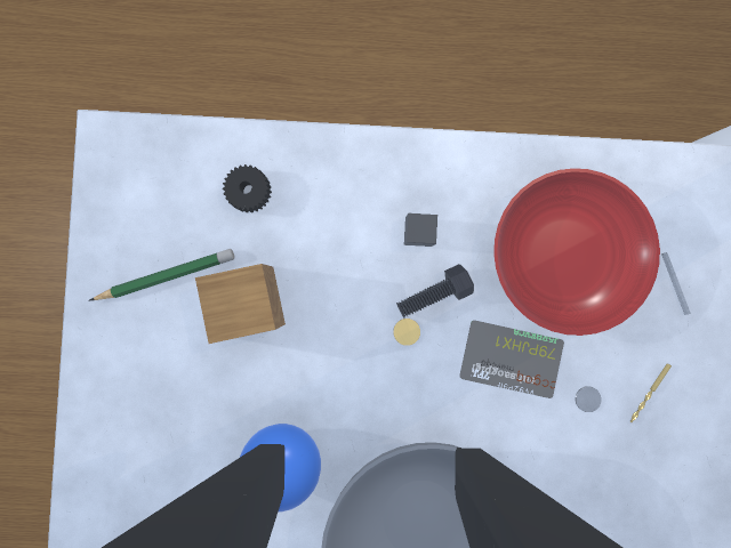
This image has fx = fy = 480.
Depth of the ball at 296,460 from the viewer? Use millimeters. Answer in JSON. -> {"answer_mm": 363}
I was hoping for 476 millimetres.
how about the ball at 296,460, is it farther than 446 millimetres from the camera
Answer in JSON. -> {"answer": false}
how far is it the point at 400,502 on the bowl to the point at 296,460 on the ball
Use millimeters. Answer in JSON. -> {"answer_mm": 116}
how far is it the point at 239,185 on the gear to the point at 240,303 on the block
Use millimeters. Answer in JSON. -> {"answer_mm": 107}
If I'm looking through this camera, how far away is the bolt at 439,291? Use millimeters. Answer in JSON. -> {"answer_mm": 410}
